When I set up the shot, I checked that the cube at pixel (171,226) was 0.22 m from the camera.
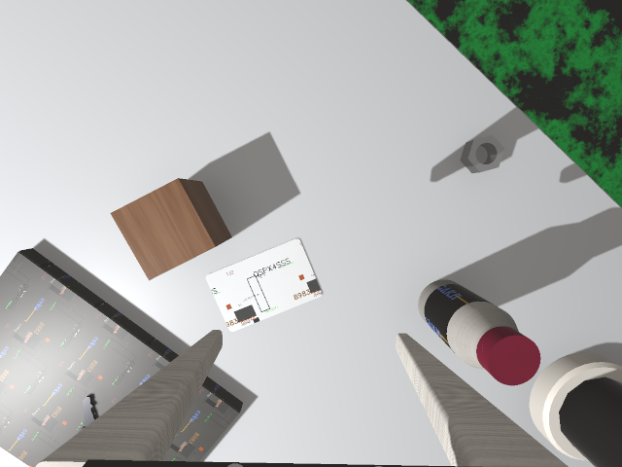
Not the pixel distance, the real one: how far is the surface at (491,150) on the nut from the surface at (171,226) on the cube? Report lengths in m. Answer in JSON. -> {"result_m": 0.246}
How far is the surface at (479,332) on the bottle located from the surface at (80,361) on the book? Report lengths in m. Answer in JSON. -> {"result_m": 0.301}
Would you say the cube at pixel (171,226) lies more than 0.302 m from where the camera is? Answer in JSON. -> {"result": false}
